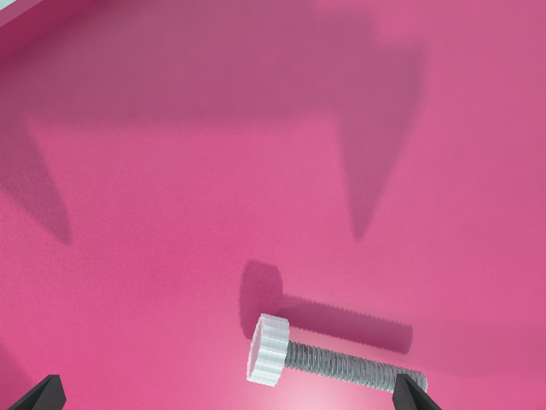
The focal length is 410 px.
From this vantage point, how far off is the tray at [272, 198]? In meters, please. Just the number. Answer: 0.149
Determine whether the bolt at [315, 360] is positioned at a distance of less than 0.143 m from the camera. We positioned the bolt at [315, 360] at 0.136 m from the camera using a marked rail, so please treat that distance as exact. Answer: yes
